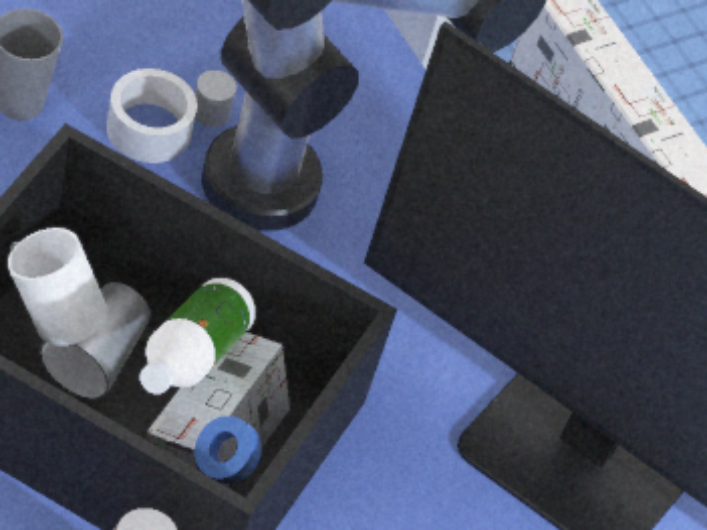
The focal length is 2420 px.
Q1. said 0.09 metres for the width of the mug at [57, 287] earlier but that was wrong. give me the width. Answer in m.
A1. I'd estimate 0.07 metres.

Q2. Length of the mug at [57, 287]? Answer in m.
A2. Probably 0.12 metres.

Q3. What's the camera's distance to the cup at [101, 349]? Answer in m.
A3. Its depth is about 2.48 metres.

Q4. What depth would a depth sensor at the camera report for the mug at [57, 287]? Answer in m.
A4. Maybe 2.41 metres.

